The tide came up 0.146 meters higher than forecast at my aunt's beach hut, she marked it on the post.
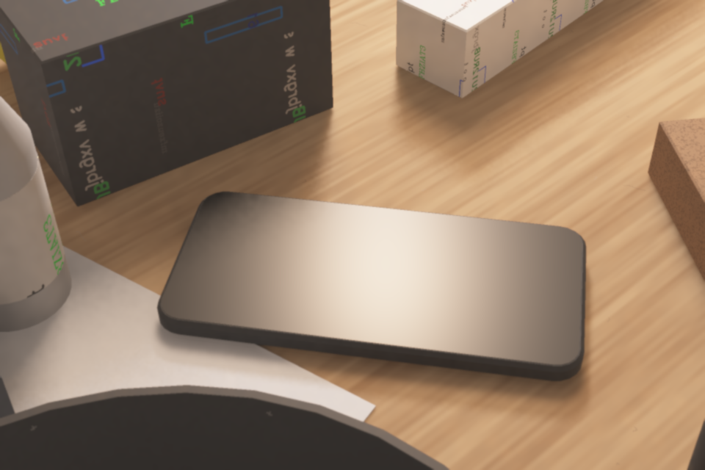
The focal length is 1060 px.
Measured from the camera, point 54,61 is 0.406 meters away.
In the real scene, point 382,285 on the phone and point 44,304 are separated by 0.128 meters, point to point.
